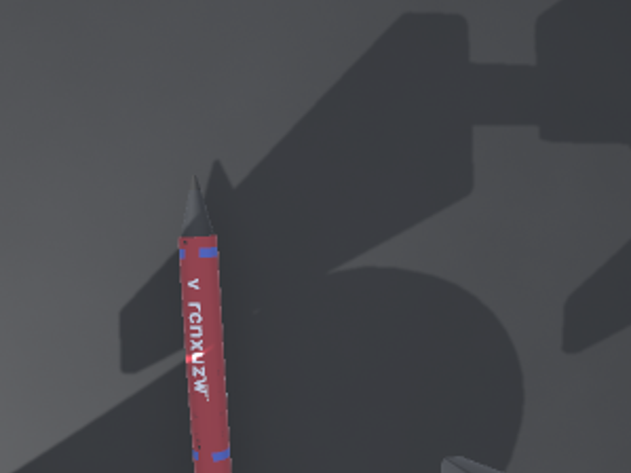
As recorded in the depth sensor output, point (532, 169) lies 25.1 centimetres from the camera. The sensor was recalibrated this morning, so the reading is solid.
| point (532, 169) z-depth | 25.1 centimetres |
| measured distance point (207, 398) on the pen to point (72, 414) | 5.5 centimetres |
